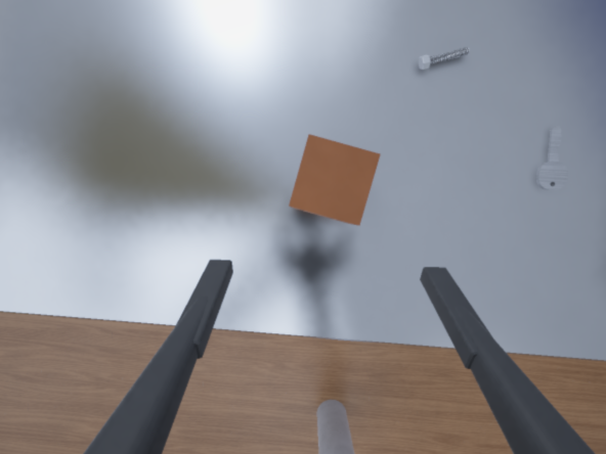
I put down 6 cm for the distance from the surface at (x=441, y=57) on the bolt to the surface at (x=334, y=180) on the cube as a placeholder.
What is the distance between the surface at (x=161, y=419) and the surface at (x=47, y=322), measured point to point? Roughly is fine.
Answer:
Around 116 cm.
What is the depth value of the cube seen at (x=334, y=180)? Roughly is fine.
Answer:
Close to 20 cm.
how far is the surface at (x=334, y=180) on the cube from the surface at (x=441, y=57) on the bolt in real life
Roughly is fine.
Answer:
Approximately 14 cm.
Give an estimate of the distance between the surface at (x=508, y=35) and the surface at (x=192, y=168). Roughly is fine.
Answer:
Close to 29 cm.
